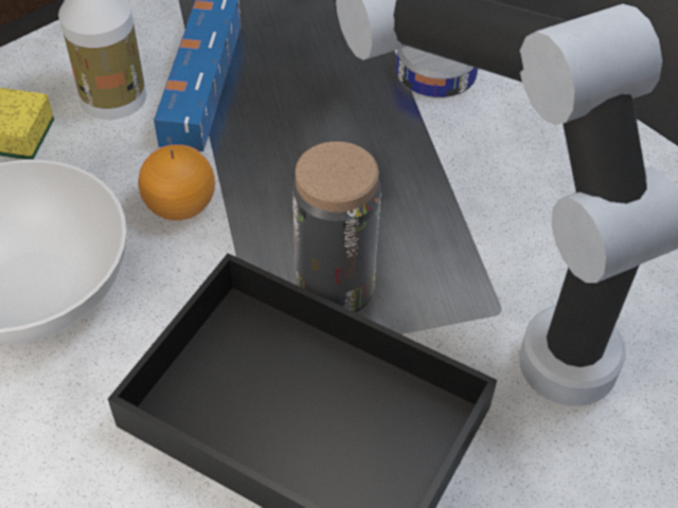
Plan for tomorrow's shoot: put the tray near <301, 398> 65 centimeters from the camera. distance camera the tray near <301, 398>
Approximately 80 centimeters.
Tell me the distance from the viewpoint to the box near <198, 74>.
Approximately 98.4 centimeters.
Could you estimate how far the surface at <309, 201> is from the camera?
Approximately 74.5 centimeters.
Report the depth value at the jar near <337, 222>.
Approximately 74.8 centimeters.
